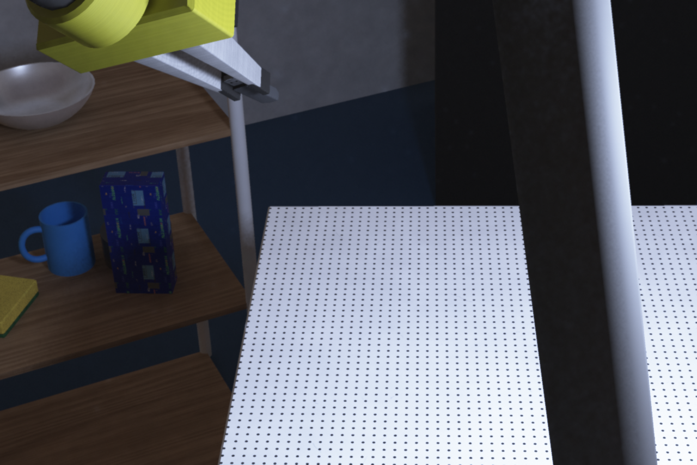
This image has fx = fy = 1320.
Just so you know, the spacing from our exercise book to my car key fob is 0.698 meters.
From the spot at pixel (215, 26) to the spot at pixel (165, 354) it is 1.434 meters.
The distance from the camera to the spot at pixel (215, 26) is 0.873 meters.
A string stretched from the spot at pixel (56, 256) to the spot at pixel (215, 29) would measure 1.115 meters.
